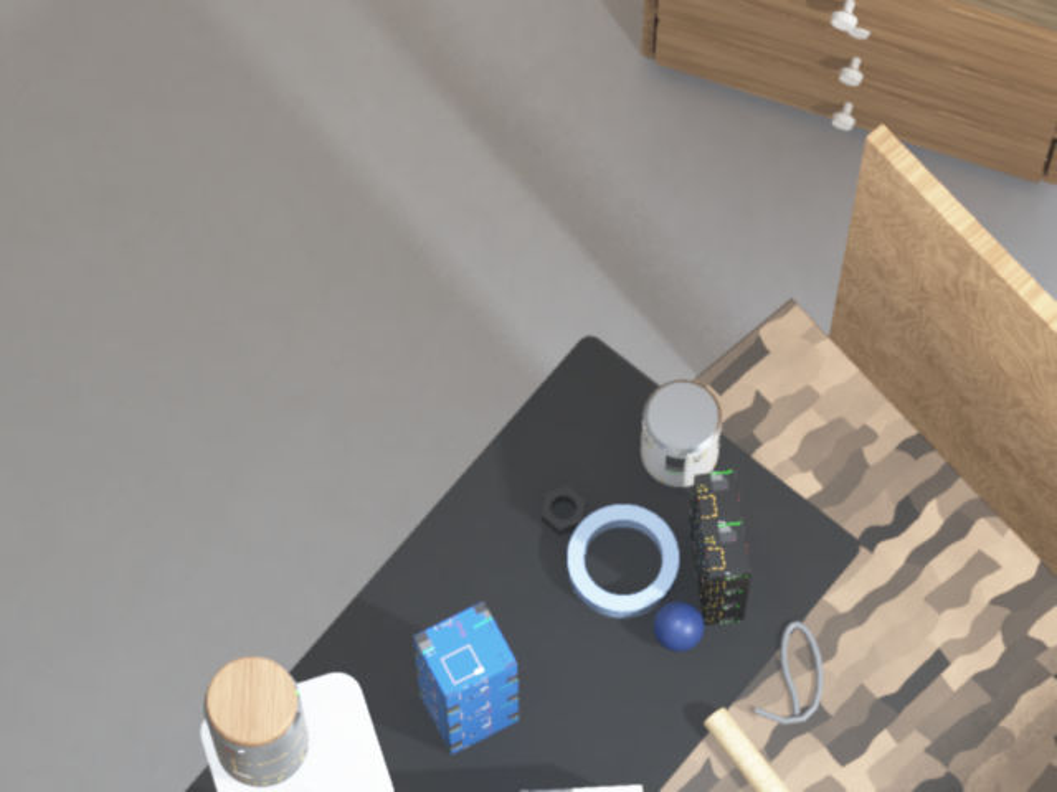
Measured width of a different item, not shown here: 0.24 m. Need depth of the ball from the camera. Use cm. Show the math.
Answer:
Real size ≈ 4.5 cm
Edges: (654, 626), (702, 626)
Size in the image = 702 - 654 = 48 px
Focal length ≈ 4190 px
Distance = focal length × real size / size in the image = 4190 × 4.5 / 48 = 392.8 cm
